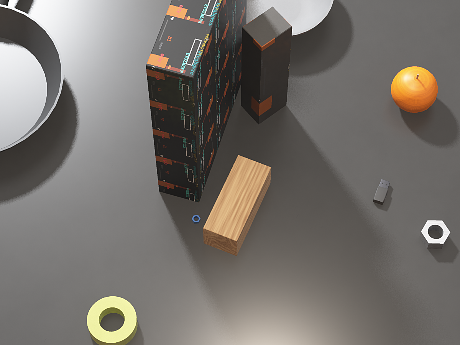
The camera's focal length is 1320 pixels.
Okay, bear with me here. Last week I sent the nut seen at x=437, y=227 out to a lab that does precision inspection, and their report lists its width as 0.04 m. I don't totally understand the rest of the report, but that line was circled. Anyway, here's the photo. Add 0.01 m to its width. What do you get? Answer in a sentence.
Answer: That would be 0.05 m.
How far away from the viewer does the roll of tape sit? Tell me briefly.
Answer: 1.97 m.
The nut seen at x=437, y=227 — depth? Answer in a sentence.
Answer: It's 2.04 m away.
